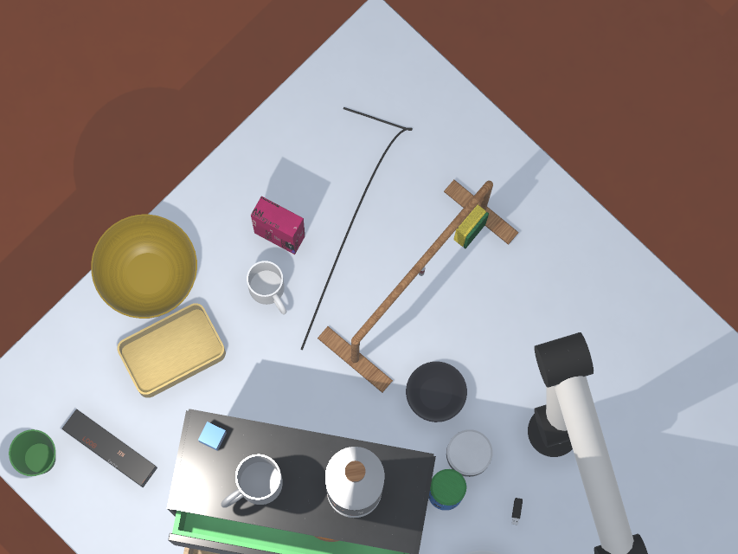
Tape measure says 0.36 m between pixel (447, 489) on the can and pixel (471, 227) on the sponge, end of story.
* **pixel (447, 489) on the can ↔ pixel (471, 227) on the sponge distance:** 0.36 m
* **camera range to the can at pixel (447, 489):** 2.82 m
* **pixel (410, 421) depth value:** 2.92 m
